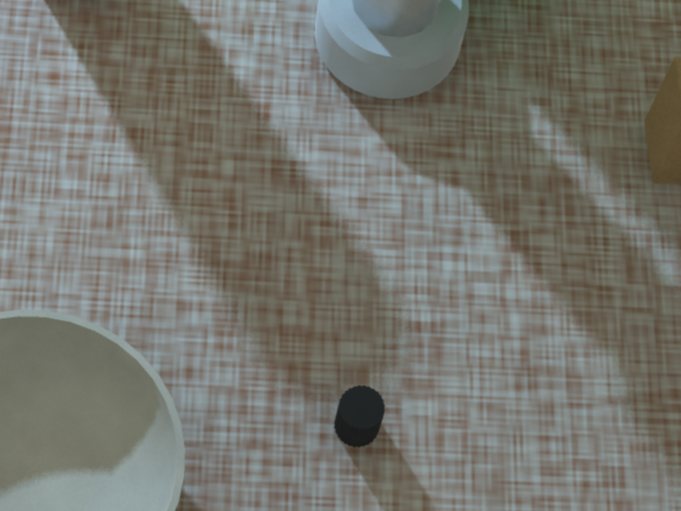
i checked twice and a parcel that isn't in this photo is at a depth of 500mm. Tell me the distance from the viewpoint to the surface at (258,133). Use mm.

approx. 894mm

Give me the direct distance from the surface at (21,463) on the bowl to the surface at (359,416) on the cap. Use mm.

approx. 142mm

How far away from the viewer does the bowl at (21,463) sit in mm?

approx. 815mm

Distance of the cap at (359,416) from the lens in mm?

approx. 816mm

